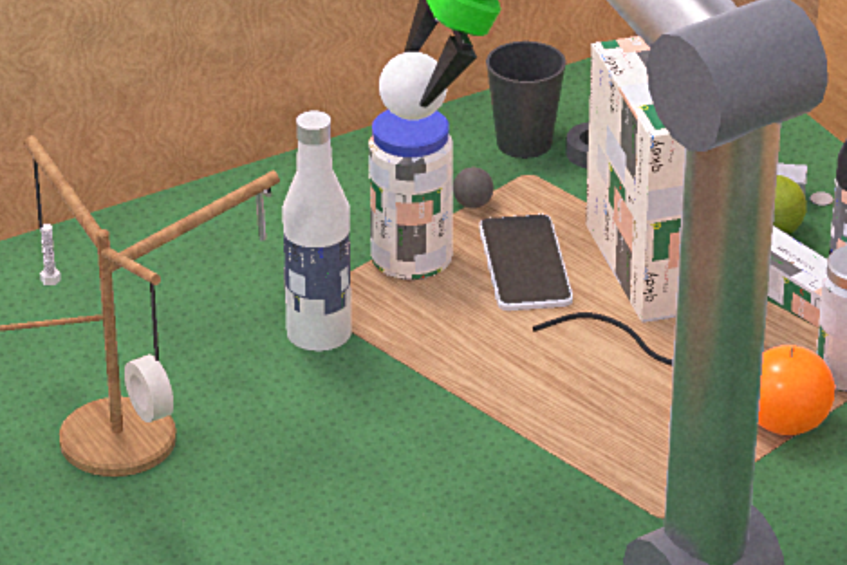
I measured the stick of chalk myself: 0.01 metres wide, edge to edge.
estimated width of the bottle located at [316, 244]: 0.06 metres
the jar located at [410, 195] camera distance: 3.05 metres
